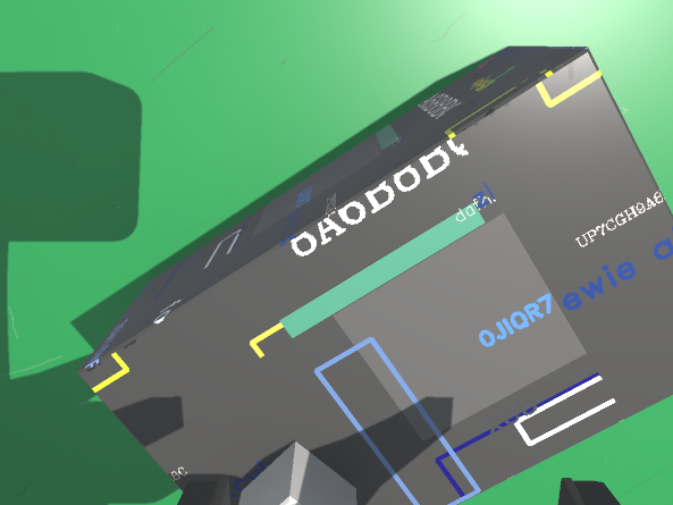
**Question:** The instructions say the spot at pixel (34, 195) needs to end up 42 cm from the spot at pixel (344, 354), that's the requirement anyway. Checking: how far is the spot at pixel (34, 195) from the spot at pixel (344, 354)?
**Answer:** Estimated: 12.9 cm.

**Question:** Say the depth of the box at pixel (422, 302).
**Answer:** Roughly 15.3 cm from the viewpoint.

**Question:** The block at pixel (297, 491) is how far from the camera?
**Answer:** 14.8 cm, roughly.

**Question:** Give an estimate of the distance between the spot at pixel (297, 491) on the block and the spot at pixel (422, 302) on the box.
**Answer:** approx 5.5 cm

